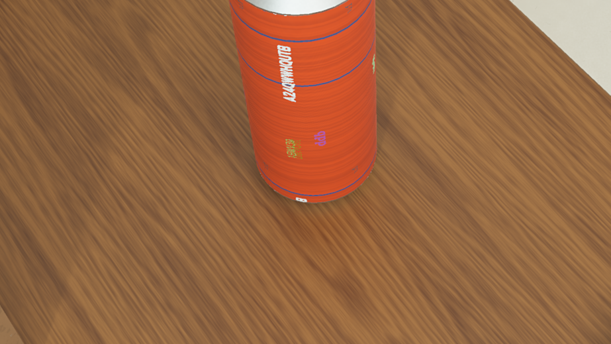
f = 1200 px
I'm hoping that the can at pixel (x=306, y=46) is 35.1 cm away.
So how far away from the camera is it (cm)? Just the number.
41.9
